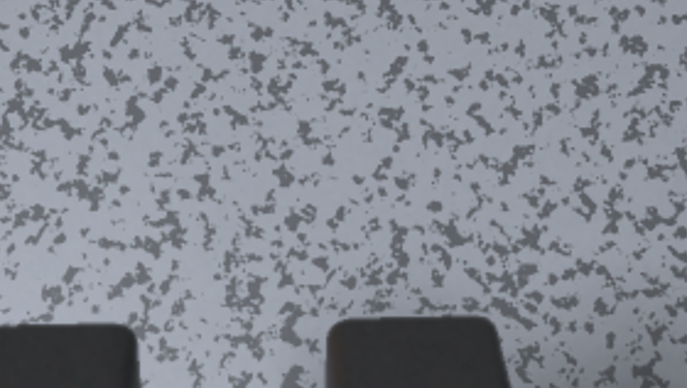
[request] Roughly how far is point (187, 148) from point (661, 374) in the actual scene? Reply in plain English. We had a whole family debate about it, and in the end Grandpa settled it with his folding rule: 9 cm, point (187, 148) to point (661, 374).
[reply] 9 cm
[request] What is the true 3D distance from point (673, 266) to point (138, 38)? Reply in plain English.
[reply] I get 10.2 cm.
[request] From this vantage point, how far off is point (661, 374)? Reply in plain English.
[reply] 25 cm from the camera.
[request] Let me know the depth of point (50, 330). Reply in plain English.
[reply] 13.4 cm from the camera.
